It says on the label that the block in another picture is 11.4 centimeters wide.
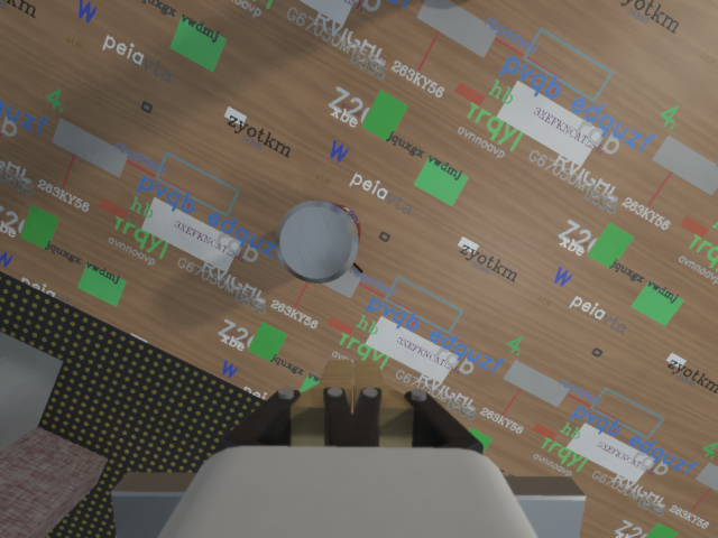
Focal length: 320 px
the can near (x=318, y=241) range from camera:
19.9 centimeters
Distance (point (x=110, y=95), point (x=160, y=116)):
5.1 centimeters
